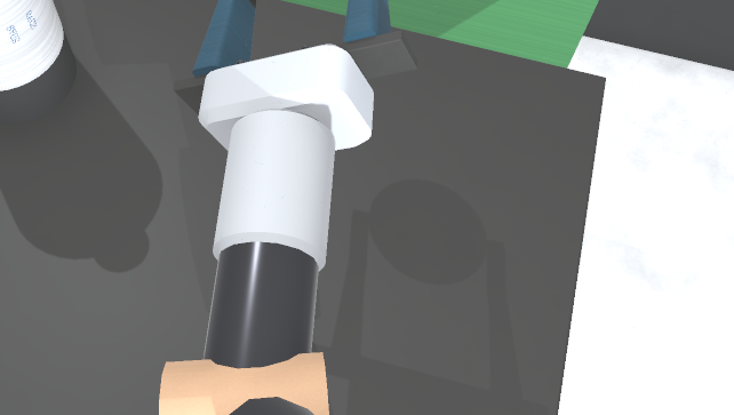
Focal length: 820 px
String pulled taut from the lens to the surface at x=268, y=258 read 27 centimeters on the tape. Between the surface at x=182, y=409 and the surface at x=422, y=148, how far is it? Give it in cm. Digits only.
29.1
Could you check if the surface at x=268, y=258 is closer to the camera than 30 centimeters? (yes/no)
Yes
